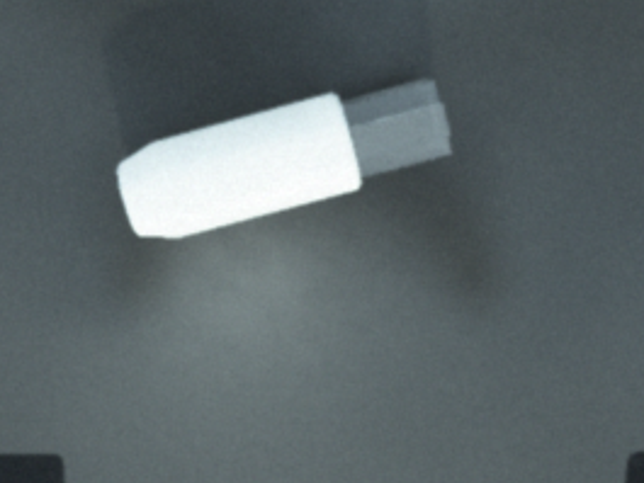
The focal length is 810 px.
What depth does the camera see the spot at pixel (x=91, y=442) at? 14.8 cm
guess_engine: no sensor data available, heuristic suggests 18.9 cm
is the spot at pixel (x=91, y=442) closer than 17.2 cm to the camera Yes
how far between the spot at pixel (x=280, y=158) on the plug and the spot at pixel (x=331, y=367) 4.4 cm
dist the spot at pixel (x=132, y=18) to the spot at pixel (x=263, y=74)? 2.3 cm
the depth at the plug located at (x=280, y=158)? 12.2 cm
